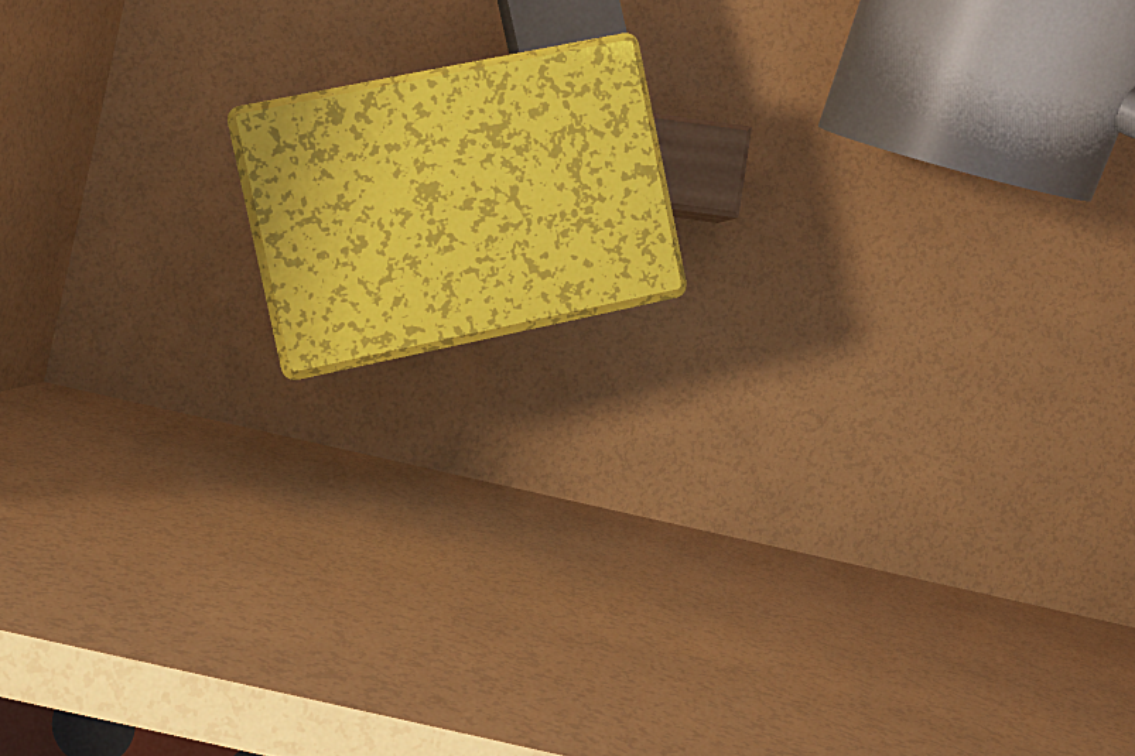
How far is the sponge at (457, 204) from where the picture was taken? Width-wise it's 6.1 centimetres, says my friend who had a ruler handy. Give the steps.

Actual size = 6.1 cm, as given
Edge pixels: (430, 69), (487, 339)
Size in pixels = sqrt((487 - 430)**2 + (339 - 69)**2) = 276 px
Focal length ~ 1220 px
Distance = focal length * actual size / size in pixels = 1220 * 6.1 / 276 = 27.0 cm
